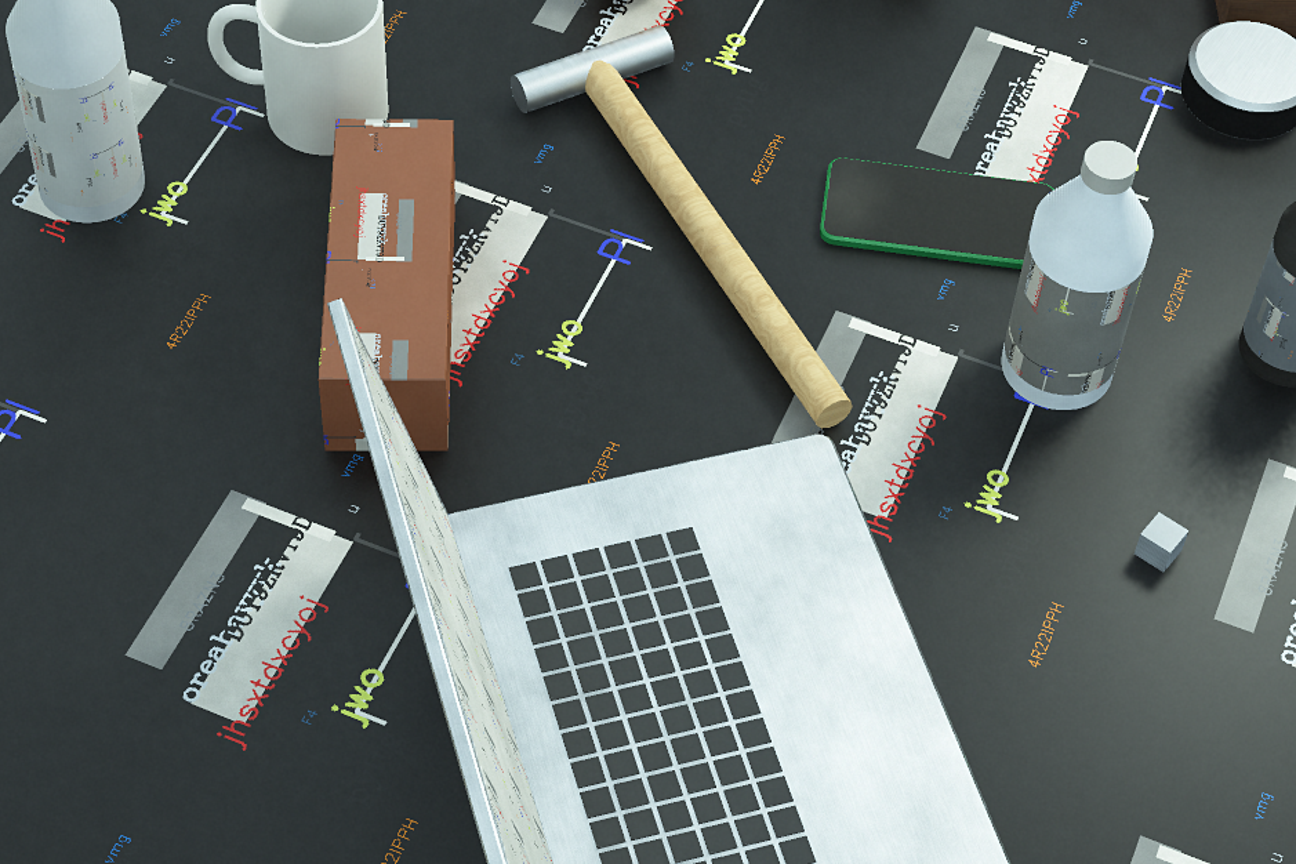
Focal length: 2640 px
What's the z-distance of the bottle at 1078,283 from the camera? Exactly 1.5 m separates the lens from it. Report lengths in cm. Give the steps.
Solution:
Distance = 150.0 cm (your figure)
There's nothing to calculate: the depth is 150.0 cm.
